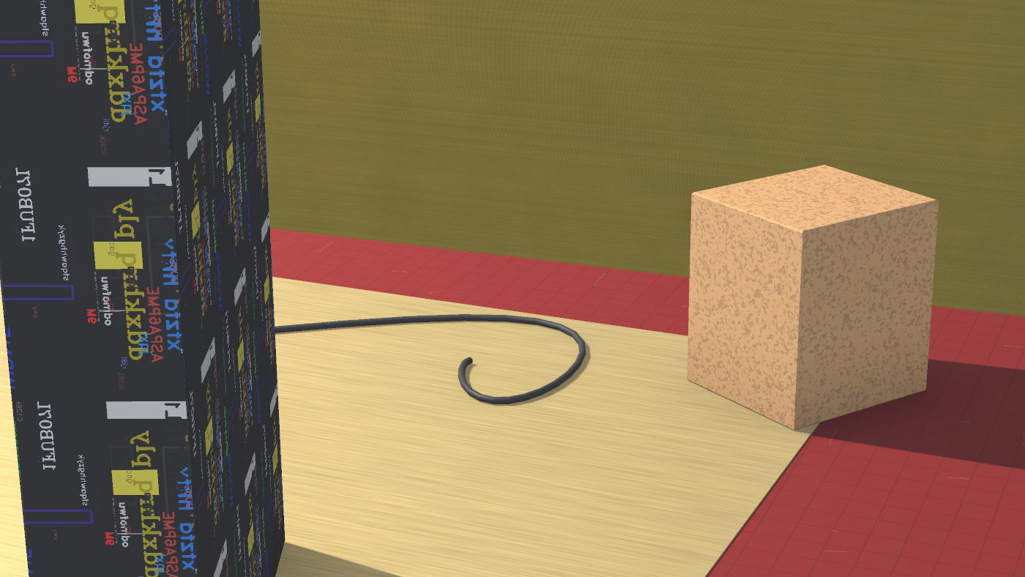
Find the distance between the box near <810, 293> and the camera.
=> 910 millimetres.
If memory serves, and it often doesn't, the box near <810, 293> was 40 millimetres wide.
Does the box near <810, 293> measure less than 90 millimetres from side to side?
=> No.
